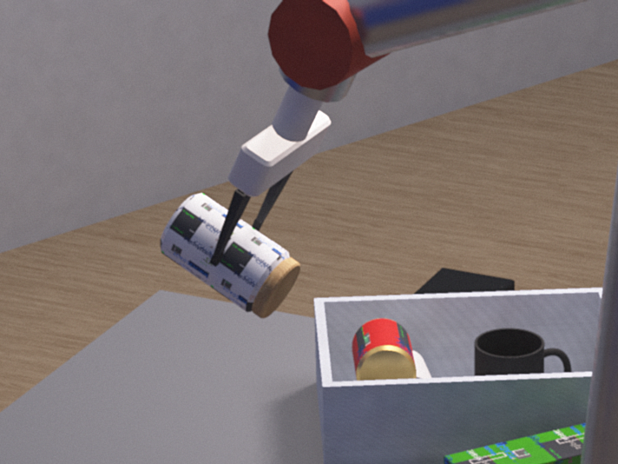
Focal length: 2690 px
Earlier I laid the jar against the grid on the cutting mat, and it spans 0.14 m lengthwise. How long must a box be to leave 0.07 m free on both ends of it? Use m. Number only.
0.28
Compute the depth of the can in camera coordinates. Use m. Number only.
2.93
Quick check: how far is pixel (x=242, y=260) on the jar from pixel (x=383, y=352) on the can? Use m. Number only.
0.28
